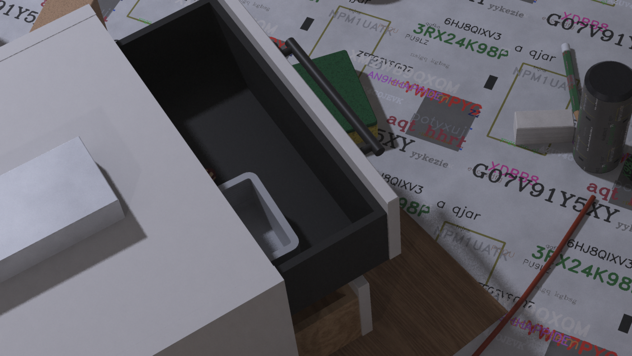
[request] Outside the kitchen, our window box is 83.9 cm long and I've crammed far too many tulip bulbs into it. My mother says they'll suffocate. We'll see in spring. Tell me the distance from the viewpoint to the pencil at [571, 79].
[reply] roughly 140.8 cm
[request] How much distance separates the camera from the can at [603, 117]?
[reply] roughly 125.8 cm
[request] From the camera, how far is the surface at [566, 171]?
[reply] roughly 134.9 cm
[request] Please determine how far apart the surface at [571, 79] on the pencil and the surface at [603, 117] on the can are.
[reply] roughly 15.8 cm
